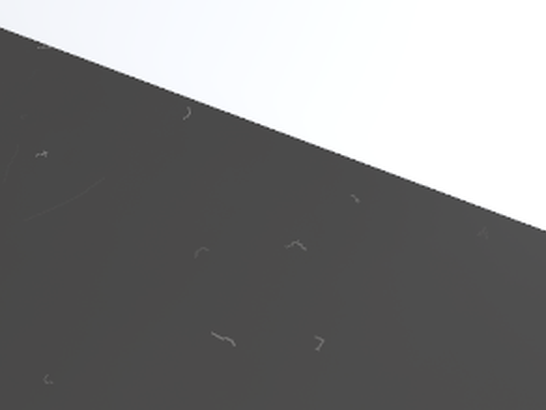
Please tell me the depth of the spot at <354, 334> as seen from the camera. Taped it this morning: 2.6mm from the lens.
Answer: About 241mm, going by the photo. Is 2.6mm a typo?
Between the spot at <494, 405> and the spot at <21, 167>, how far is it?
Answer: 192mm
